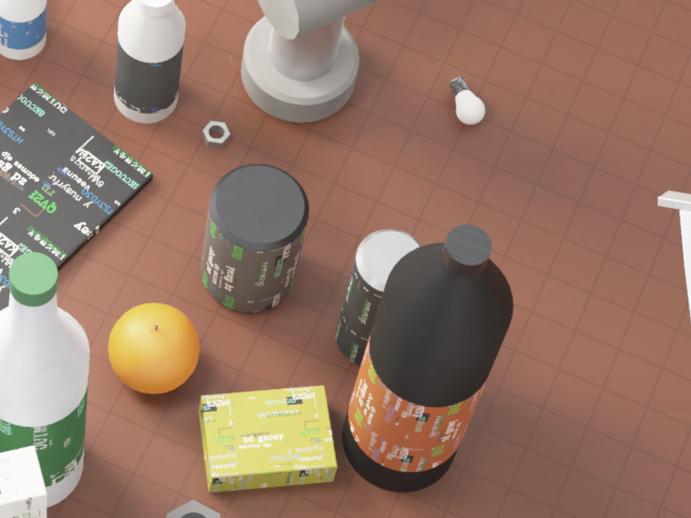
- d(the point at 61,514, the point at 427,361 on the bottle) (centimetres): 33
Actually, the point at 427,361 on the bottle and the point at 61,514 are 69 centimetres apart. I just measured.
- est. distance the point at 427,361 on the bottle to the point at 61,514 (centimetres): 69
